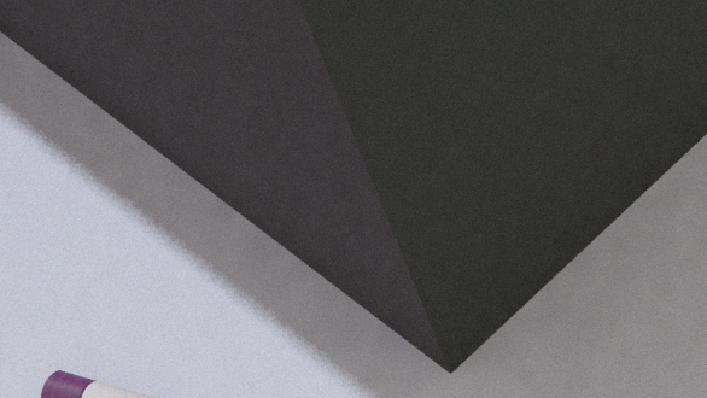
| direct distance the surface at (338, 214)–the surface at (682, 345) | 0.11 m |
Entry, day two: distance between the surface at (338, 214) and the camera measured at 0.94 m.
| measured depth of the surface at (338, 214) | 0.94 m |
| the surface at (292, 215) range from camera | 0.98 m |
